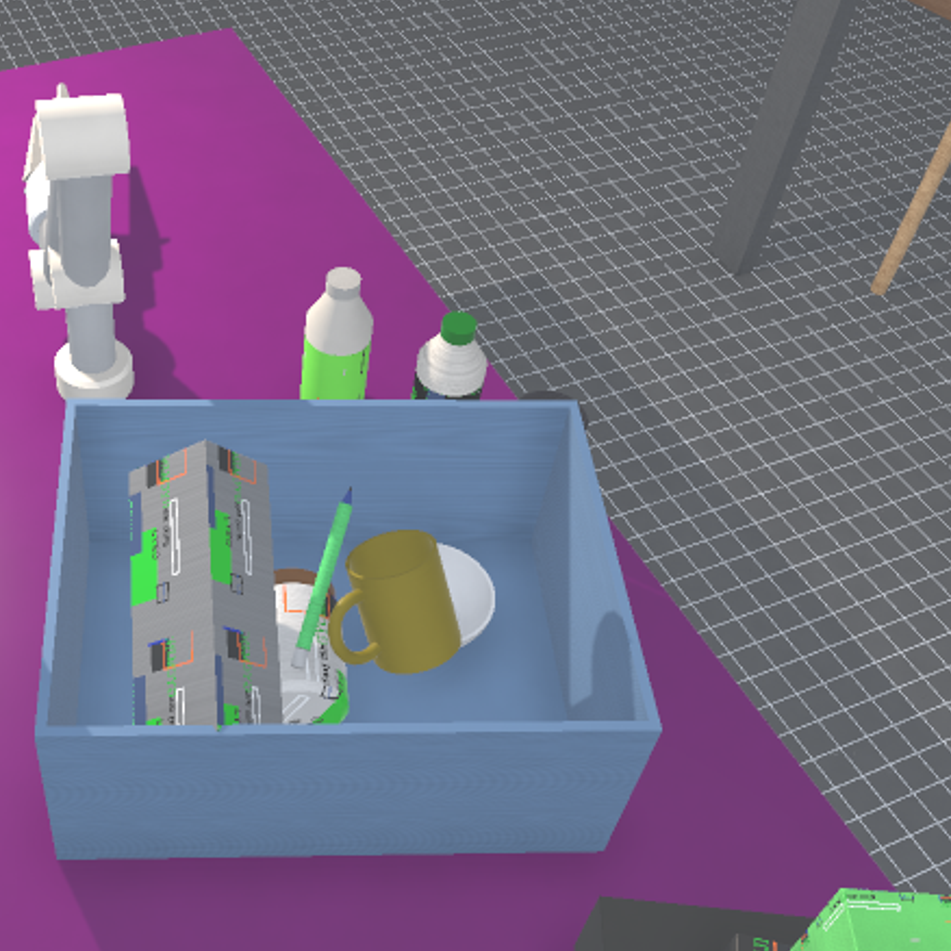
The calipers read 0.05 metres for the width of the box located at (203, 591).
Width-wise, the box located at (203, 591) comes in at 0.05 metres.
